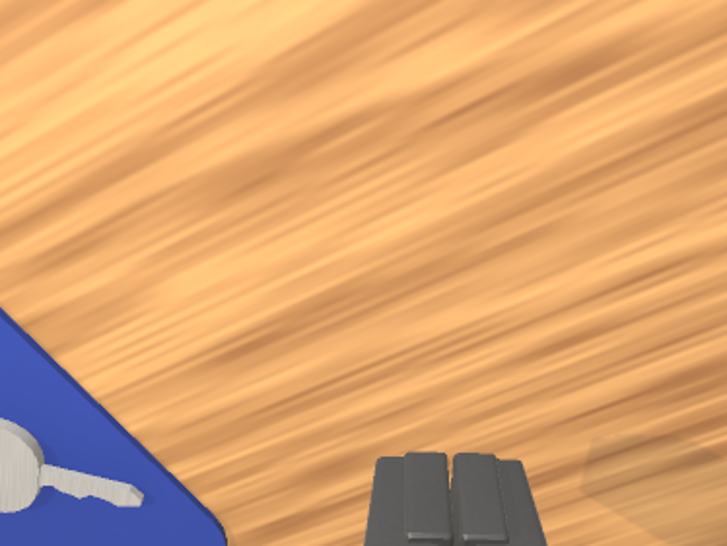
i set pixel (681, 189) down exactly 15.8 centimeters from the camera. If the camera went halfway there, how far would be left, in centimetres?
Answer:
7.9 cm
